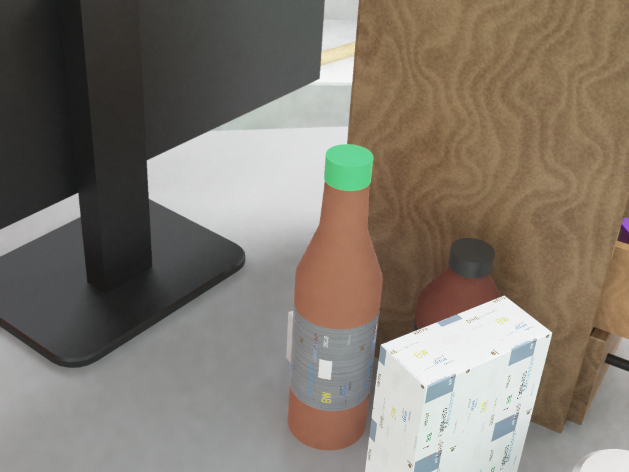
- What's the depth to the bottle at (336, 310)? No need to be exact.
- ~61 cm
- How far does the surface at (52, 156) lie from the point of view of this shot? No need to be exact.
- ~73 cm
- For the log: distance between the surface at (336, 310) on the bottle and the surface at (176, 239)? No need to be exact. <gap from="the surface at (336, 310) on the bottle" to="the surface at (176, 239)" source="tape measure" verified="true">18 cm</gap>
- 18 cm
